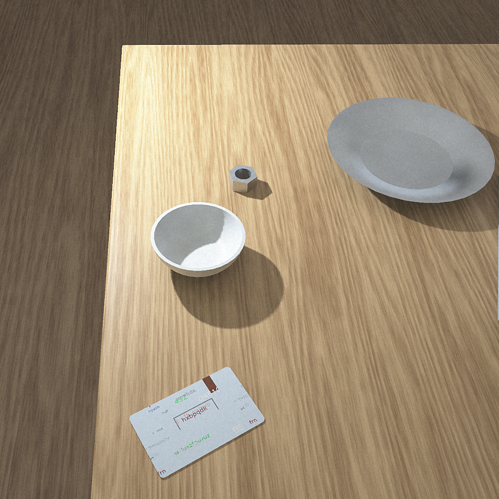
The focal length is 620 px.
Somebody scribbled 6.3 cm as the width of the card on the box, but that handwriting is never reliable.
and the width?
5.3 cm
